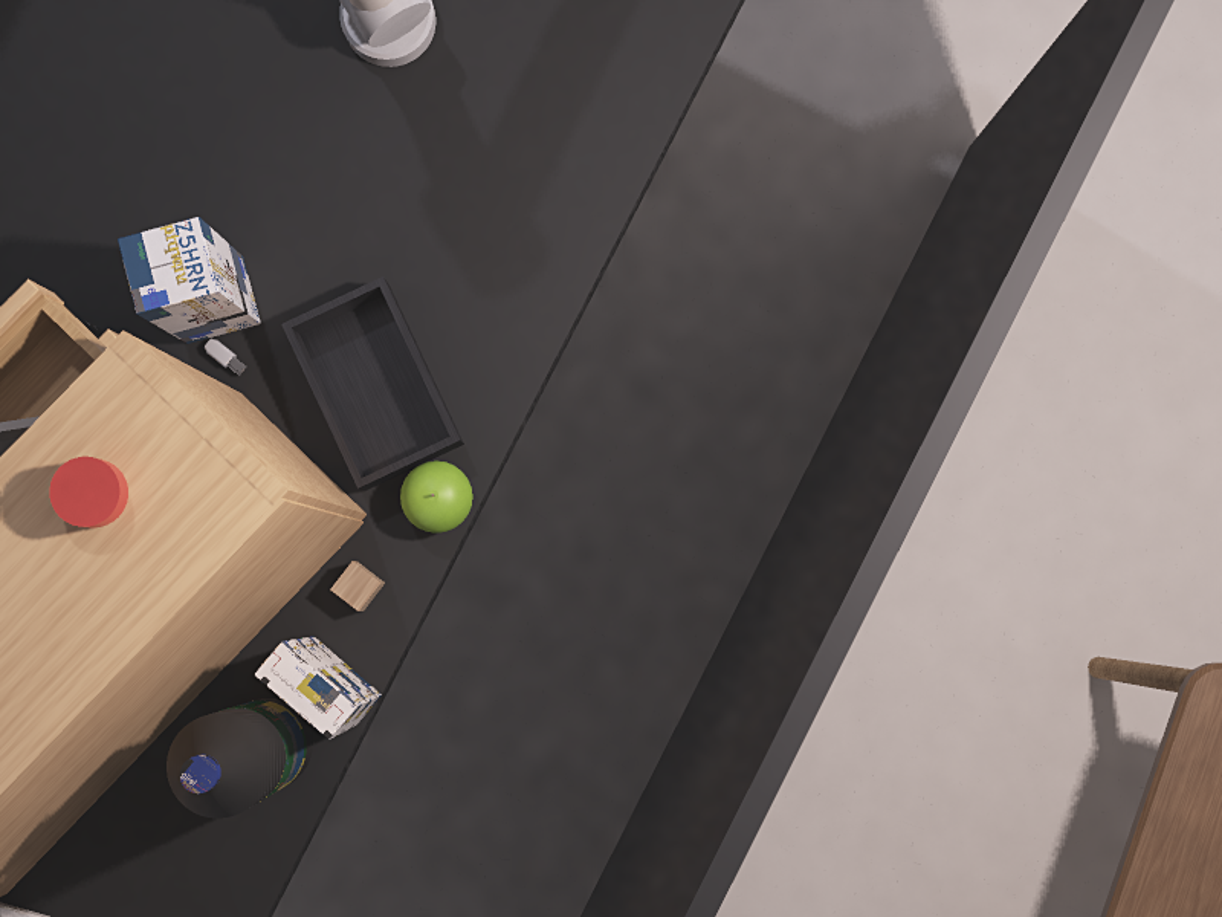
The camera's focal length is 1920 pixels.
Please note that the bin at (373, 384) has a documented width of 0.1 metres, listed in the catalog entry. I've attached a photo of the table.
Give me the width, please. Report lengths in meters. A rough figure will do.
0.1 metres.
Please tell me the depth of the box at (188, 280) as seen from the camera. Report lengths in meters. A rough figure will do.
1.5 metres.
